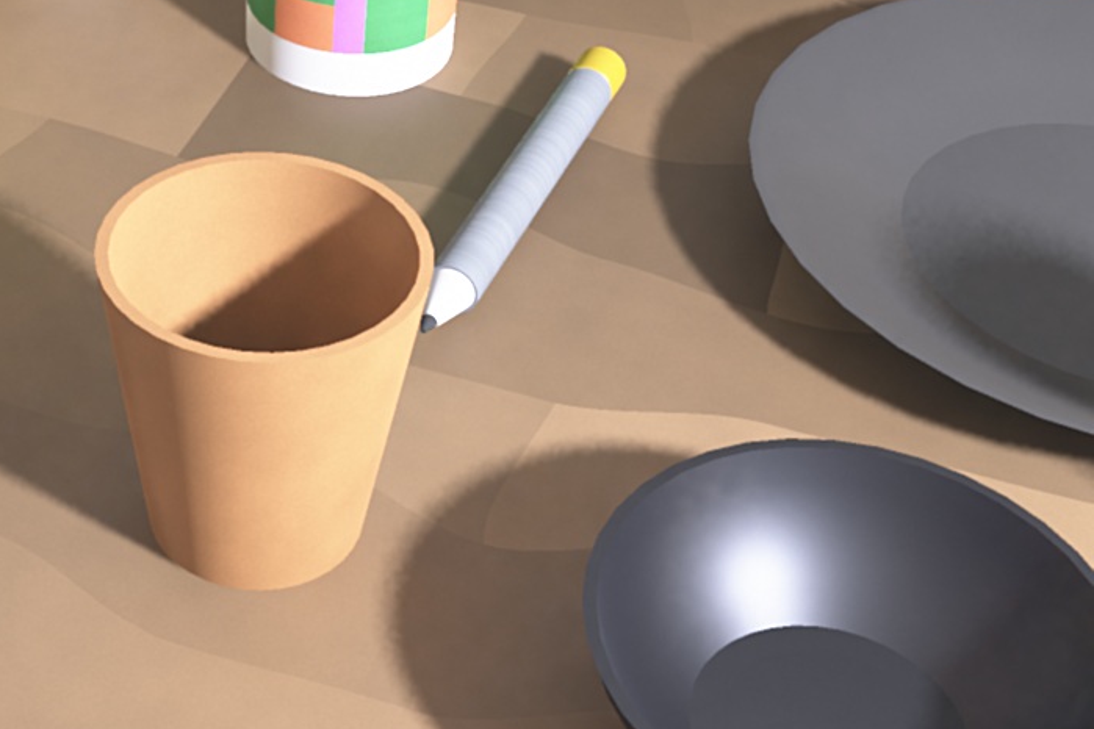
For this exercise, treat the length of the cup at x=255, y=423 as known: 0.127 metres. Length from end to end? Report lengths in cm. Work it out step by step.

Physical size = 12.7 cm (your figure)
No estimate is needed, so the answer is 12.7 cm.
